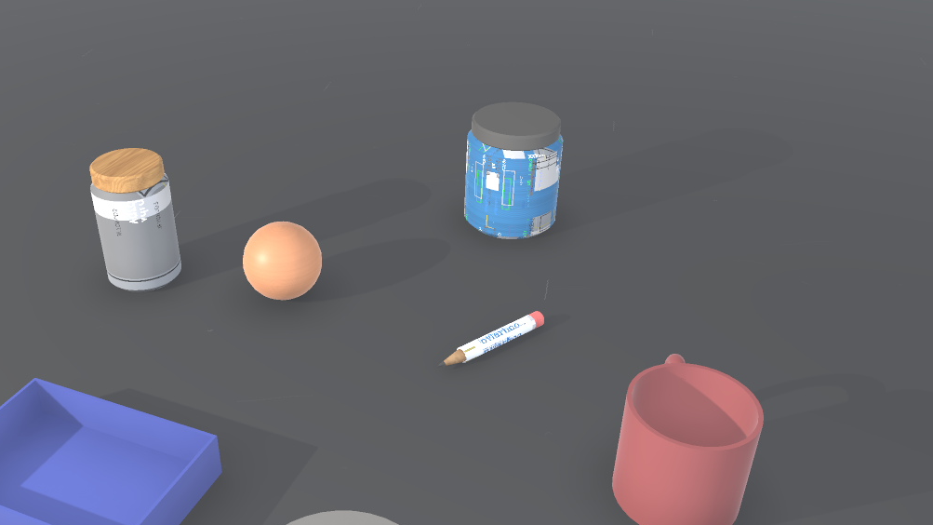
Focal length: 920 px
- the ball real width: 6.4 centimetres
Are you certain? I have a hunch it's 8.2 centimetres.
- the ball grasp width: 6.4 centimetres
